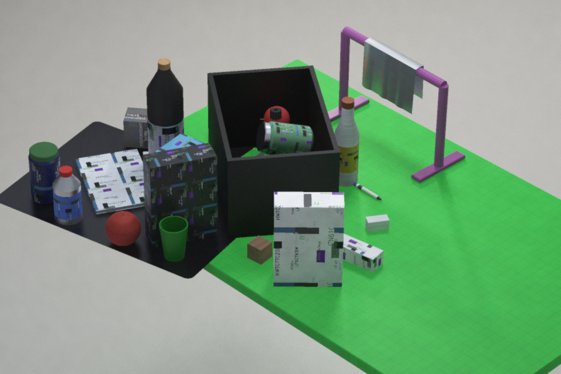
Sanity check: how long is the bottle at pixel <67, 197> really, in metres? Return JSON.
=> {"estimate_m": 0.15}
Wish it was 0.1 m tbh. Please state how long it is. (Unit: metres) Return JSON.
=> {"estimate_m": 0.15}
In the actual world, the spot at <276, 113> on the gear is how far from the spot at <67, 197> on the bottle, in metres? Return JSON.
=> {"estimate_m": 0.55}
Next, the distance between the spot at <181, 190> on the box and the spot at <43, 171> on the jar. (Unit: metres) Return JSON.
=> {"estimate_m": 0.36}
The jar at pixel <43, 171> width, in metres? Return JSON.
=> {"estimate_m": 0.07}
